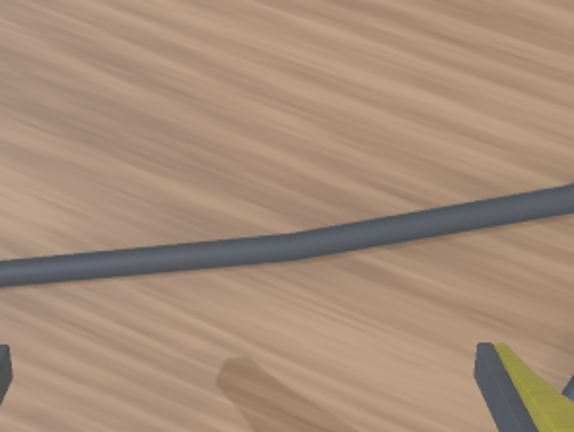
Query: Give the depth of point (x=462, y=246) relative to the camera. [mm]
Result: About 156 millimeters.
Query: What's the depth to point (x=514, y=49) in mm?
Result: About 157 millimeters.
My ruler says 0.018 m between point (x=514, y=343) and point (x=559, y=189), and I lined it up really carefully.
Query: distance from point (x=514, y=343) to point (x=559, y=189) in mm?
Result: 18 millimeters.
